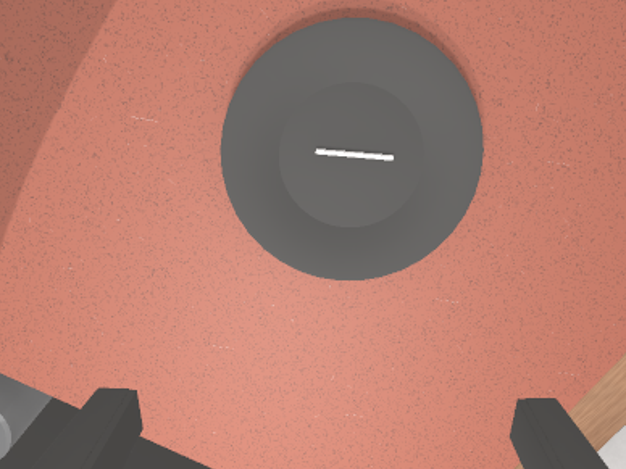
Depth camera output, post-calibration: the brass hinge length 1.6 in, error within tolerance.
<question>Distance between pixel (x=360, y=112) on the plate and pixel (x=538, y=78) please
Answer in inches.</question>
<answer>5.8 in.</answer>
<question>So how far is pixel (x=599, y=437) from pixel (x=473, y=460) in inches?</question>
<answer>59.9 in.</answer>
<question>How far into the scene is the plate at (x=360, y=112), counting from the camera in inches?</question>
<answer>14.9 in.</answer>
